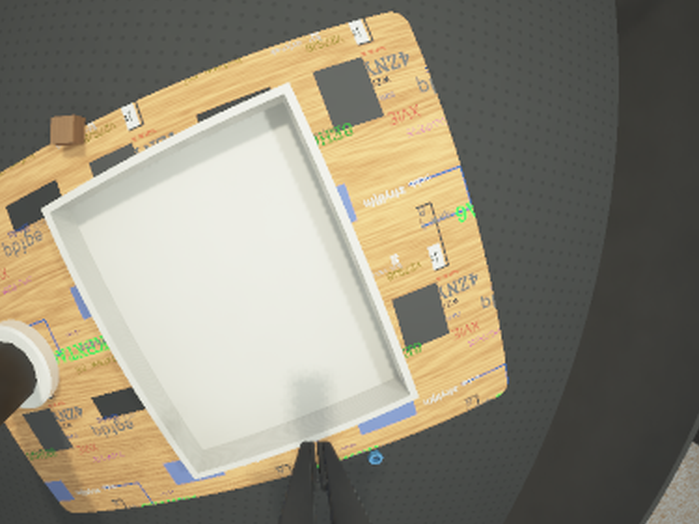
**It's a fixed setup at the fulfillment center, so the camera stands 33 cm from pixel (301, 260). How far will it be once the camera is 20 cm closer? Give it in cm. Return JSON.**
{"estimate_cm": 13}

